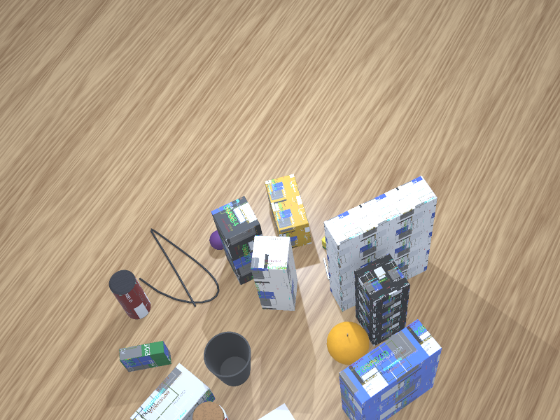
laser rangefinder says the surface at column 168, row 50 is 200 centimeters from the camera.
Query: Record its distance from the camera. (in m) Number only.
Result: 2
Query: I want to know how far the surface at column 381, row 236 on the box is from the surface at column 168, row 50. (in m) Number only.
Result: 0.88
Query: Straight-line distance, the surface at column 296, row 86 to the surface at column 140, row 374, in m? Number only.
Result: 0.77
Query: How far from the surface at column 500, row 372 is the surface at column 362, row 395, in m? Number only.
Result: 0.36
